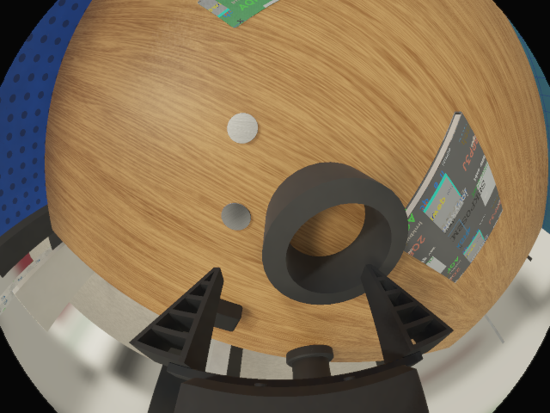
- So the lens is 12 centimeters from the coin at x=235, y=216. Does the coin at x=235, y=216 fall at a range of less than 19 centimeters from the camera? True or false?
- true
